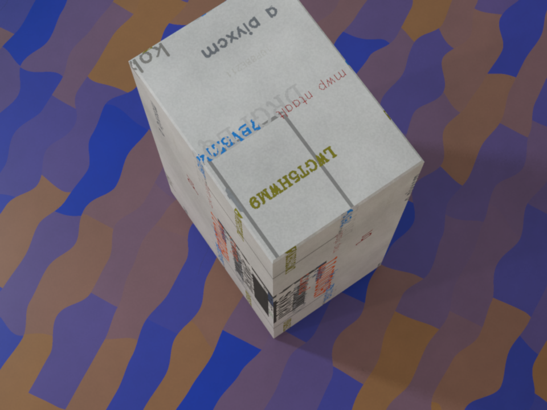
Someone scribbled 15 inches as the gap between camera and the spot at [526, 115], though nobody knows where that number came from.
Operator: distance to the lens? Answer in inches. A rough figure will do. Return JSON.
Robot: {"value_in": 21}
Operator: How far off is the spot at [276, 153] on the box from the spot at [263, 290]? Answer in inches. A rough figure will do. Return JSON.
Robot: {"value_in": 3}
